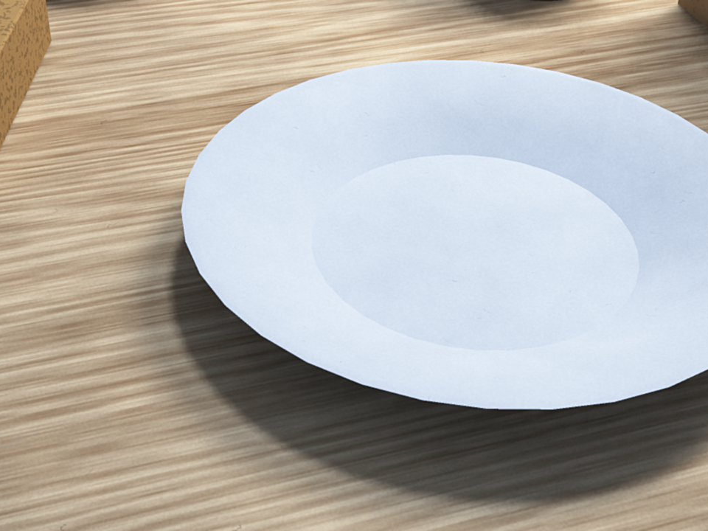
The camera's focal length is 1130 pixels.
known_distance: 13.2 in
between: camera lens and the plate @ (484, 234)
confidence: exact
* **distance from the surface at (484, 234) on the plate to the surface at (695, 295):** 2.5 in
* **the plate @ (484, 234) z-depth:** 13.2 in
